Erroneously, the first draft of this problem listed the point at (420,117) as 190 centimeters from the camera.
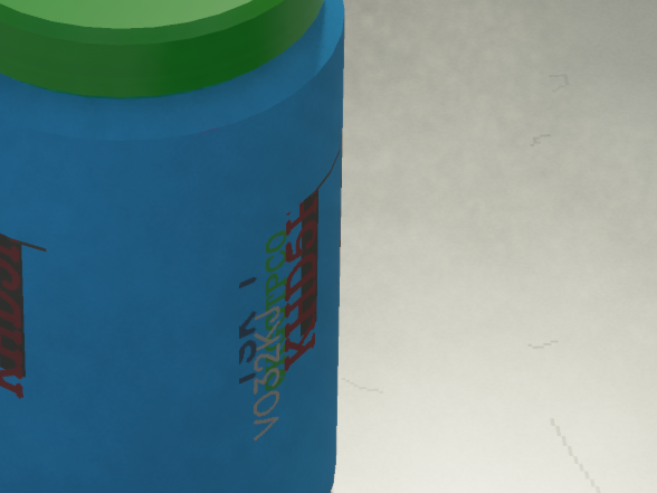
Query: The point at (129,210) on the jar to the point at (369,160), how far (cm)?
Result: 17.8 centimeters
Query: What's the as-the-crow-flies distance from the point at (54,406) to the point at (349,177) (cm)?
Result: 15.4 centimeters
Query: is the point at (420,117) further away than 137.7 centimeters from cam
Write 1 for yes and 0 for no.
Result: 0
